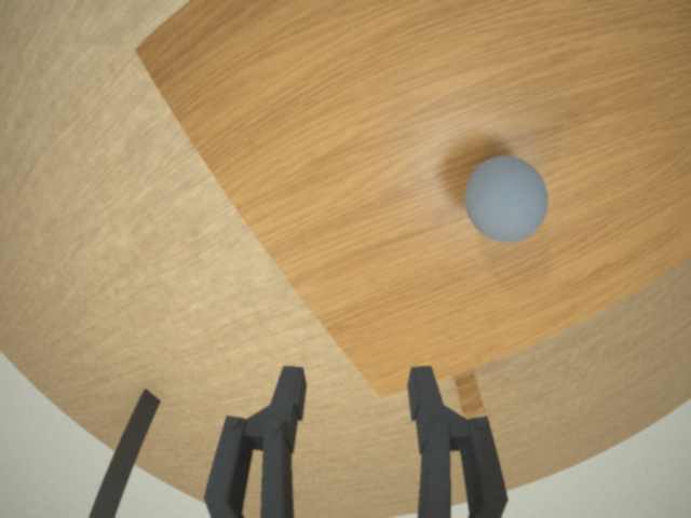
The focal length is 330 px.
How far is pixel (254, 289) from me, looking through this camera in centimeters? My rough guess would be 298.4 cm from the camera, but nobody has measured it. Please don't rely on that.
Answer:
142.7 cm
